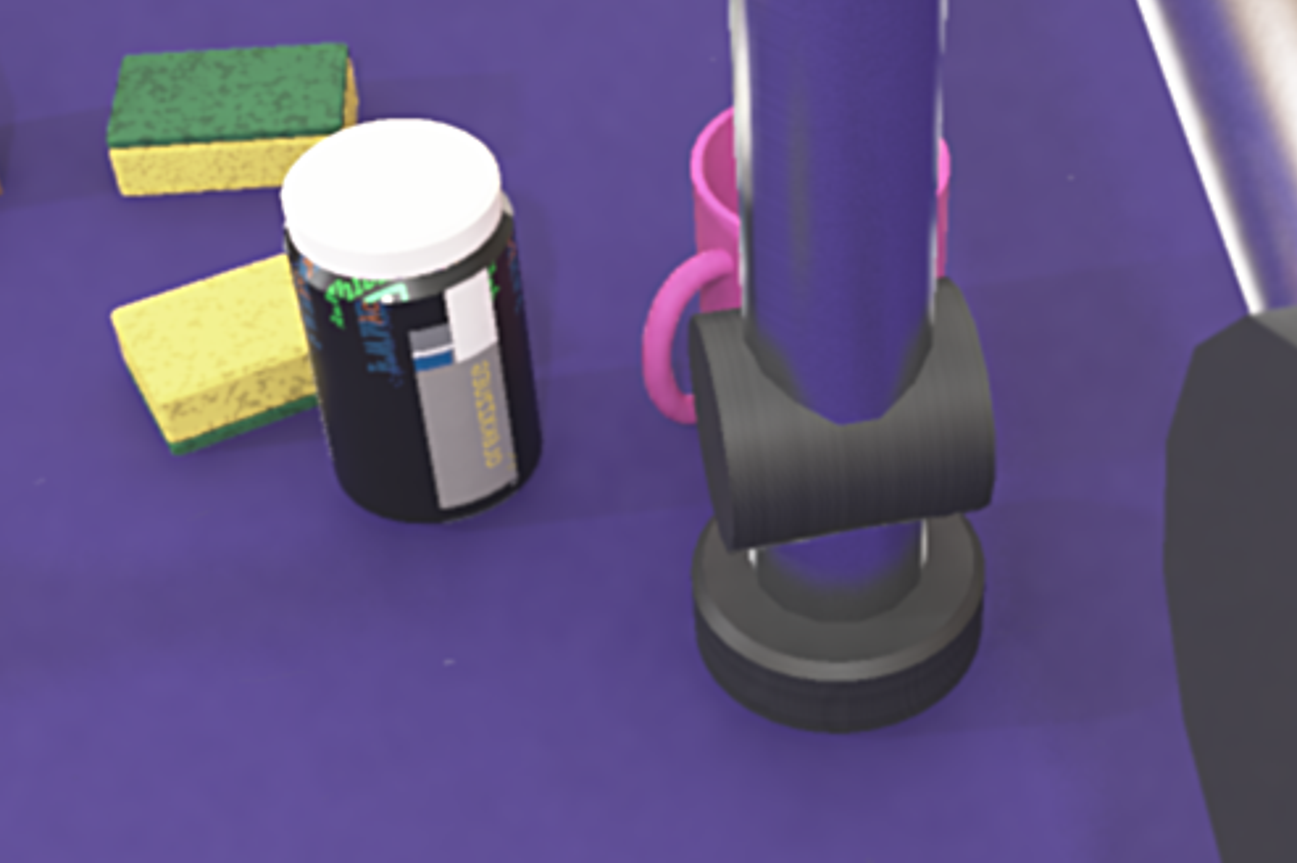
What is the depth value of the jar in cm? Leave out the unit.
71
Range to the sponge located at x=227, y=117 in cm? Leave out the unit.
90.2
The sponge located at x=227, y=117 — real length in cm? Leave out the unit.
9.8
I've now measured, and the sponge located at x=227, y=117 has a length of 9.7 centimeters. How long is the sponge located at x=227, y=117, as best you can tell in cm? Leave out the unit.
9.7
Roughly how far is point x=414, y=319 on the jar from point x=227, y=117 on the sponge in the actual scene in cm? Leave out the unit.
24.2
